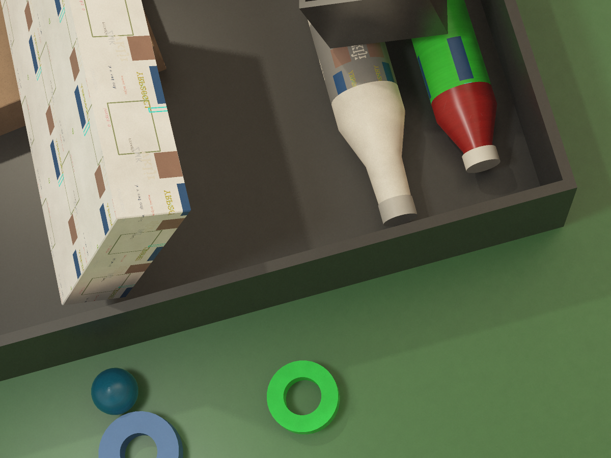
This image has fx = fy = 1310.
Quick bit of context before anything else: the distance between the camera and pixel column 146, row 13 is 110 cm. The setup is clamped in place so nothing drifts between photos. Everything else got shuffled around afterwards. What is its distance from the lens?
110 cm.

